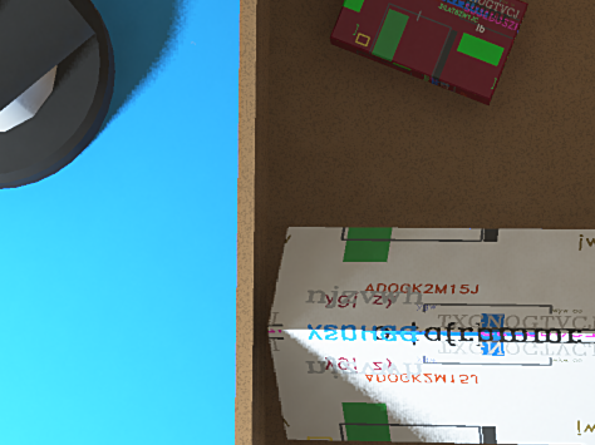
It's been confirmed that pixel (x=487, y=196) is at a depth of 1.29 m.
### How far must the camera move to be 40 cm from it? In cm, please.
89 cm

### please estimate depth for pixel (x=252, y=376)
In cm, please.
117.5 cm

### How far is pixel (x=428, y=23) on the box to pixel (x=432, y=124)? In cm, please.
5.2 cm

